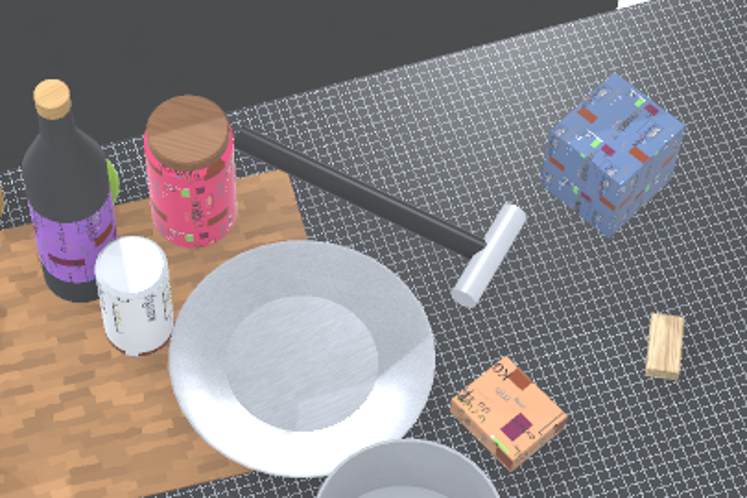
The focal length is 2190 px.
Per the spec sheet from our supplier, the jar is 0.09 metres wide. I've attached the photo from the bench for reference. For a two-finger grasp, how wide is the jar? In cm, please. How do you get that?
Real span = 9.0 cm (as stated)
Answer: 9.0 cm
